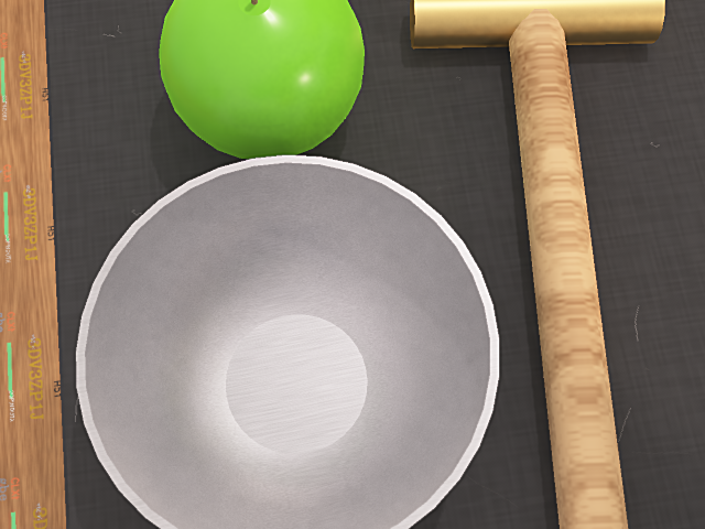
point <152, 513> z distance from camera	29.6 cm
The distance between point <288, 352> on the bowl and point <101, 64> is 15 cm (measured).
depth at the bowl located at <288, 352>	34.5 cm
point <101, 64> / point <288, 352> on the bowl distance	15 cm
